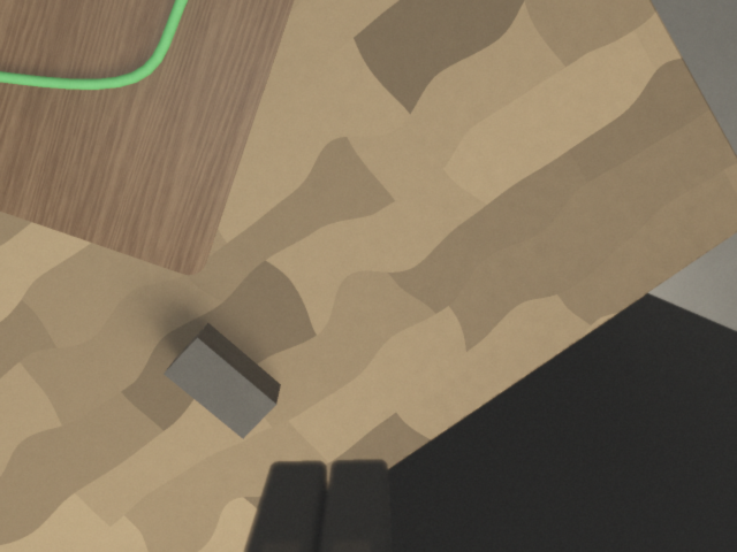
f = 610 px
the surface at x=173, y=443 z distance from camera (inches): 15
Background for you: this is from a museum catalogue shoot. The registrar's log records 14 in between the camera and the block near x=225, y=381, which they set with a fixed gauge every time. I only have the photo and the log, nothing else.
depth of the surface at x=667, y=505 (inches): 18
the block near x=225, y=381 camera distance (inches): 14
